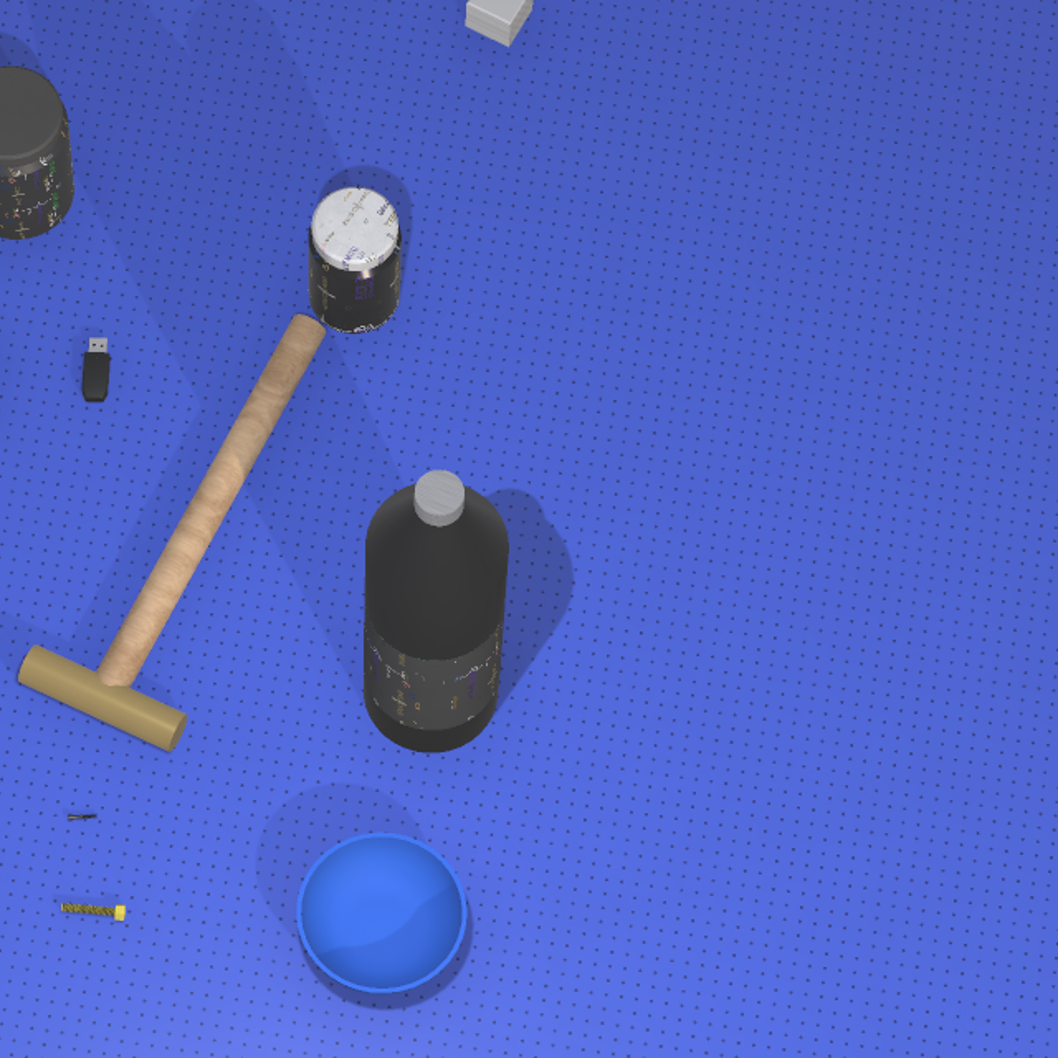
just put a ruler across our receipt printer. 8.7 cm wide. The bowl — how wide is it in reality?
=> 11 cm
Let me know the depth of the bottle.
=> 330 cm
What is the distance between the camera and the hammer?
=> 354 cm
